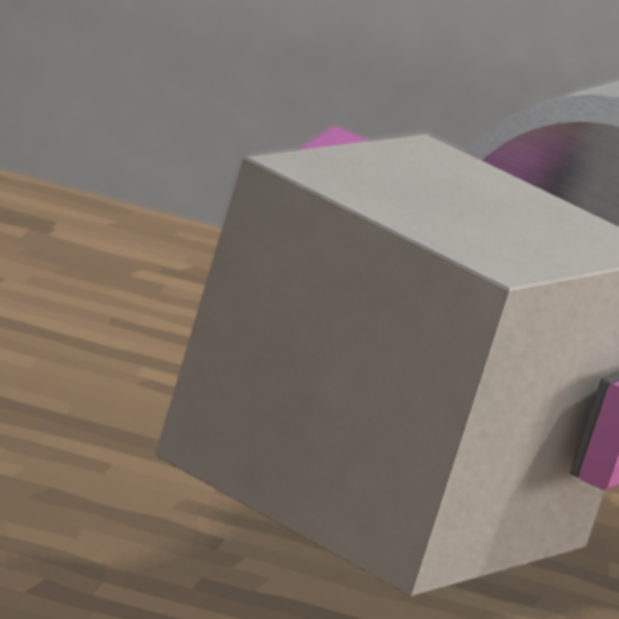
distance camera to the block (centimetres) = 73
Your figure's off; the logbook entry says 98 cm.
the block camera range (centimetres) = 98
